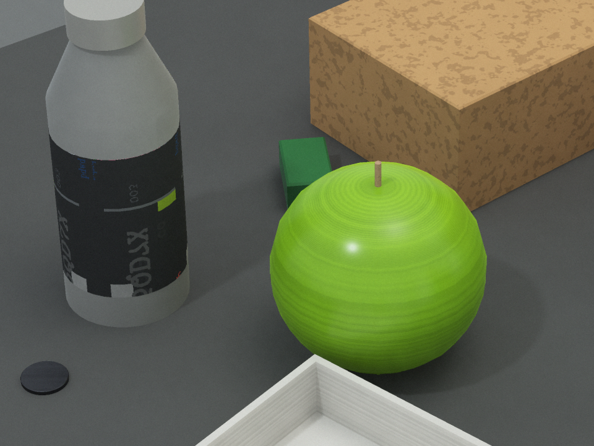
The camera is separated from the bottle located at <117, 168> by 32.4 inches.
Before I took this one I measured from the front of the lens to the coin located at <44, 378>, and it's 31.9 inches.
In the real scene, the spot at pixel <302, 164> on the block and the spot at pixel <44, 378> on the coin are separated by 6.1 inches, point to point.
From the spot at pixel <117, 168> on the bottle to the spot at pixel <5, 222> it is 4.6 inches.
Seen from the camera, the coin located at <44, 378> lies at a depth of 31.9 inches.
